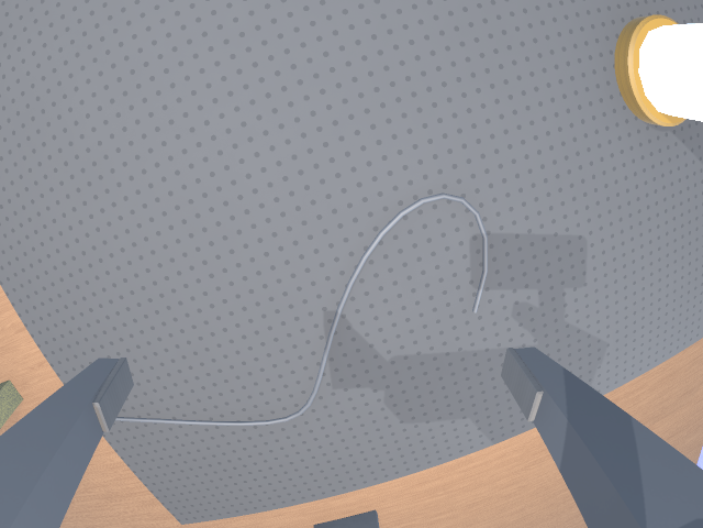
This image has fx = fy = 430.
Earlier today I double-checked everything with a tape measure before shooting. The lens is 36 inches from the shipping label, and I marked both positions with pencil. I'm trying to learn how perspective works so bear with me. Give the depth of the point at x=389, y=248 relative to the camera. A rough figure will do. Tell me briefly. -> Measured from the camera, the point at x=389, y=248 is 12 inches away.
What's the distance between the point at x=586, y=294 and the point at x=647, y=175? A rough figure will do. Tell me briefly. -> A string stretched from the point at x=586, y=294 to the point at x=647, y=175 would measure 5 inches.
